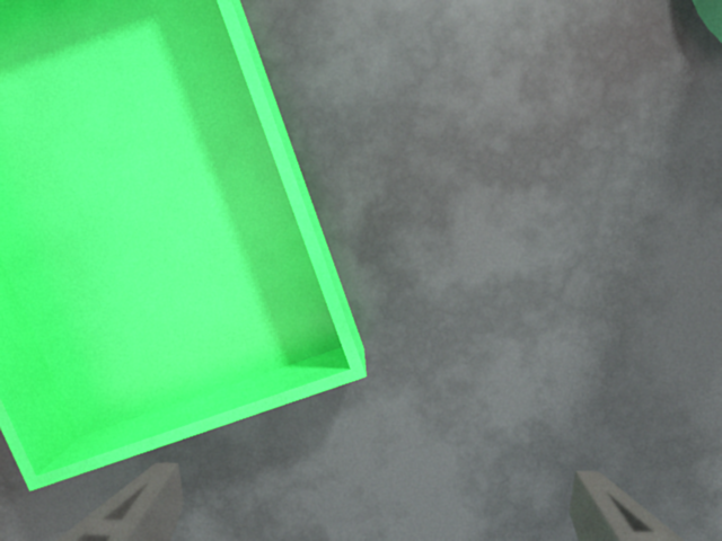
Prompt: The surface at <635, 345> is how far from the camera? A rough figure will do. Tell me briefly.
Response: Approximately 24 cm.

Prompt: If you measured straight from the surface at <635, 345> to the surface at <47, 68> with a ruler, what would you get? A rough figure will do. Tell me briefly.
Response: About 27 cm.

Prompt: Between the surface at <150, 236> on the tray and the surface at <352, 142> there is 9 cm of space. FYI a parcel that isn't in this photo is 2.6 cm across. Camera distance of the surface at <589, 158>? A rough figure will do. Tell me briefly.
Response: 22 cm from the camera.

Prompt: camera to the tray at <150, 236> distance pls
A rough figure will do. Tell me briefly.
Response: Depth: 22 cm.

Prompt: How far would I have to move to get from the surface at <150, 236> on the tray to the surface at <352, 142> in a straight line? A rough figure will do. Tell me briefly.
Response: 9 cm, going by the figure you gave.

